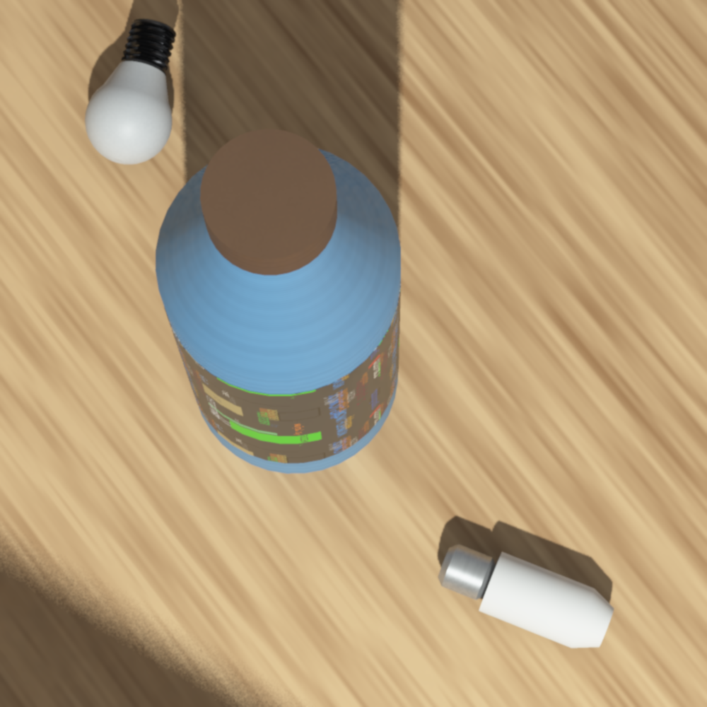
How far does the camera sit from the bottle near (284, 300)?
21.1 inches
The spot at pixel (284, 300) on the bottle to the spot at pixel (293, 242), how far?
1.1 inches
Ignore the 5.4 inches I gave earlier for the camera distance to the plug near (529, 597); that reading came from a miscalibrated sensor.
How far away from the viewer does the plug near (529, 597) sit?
25.2 inches
